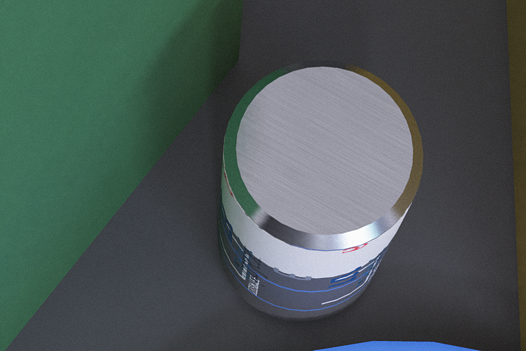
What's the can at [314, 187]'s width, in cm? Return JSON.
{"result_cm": 6.5}
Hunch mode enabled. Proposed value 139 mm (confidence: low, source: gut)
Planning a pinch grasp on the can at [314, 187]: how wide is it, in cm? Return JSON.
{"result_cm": 6.5}
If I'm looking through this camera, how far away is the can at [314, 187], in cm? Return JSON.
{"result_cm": 44.6}
